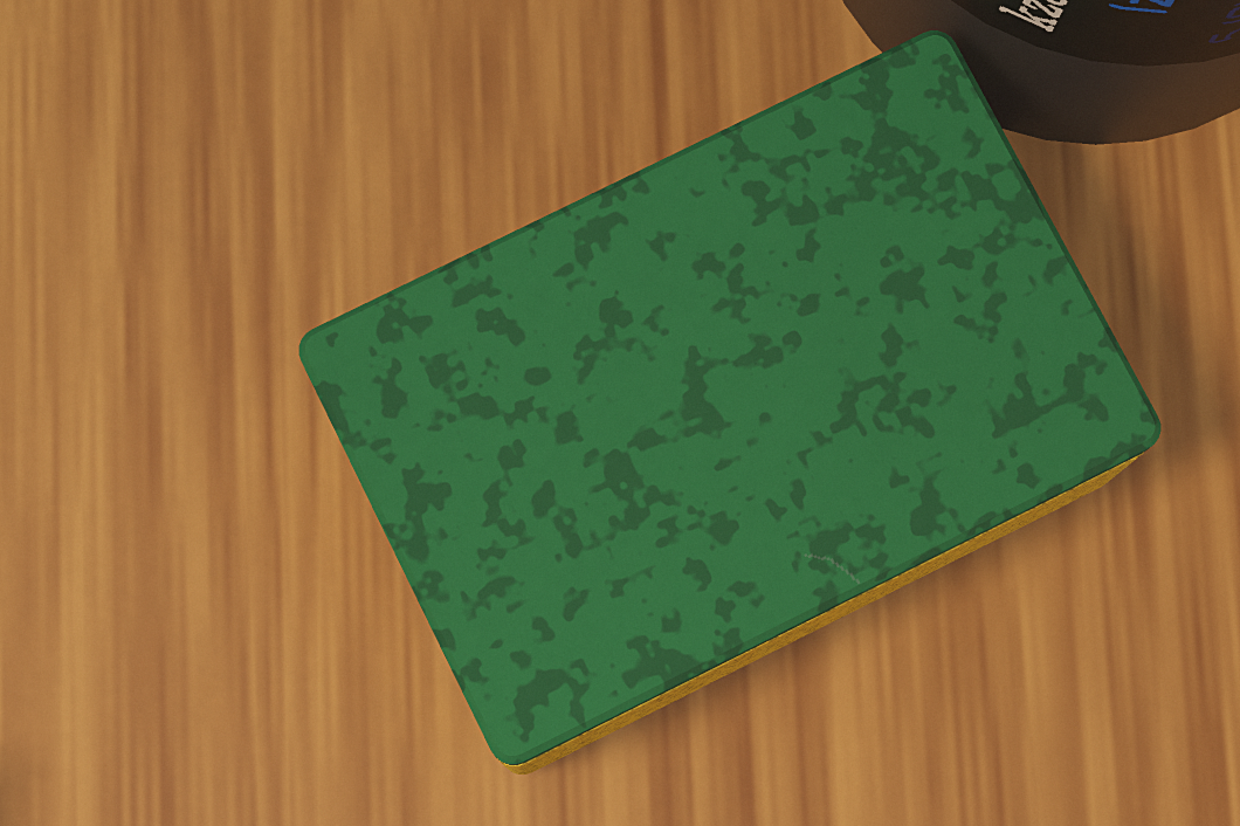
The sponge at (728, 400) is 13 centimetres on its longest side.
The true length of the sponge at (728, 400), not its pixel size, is 13 centimetres.
